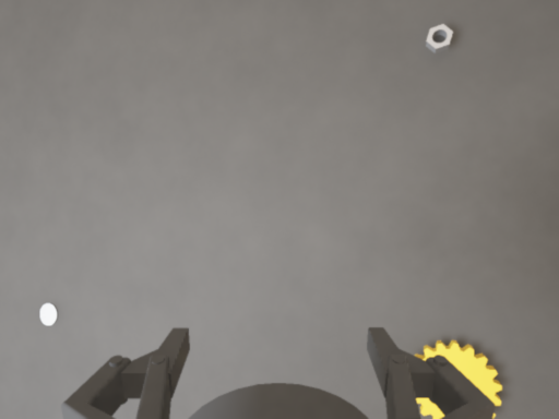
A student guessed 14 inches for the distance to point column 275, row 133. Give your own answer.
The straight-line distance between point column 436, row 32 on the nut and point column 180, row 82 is 8.7 inches.
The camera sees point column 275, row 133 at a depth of 12.8 inches.
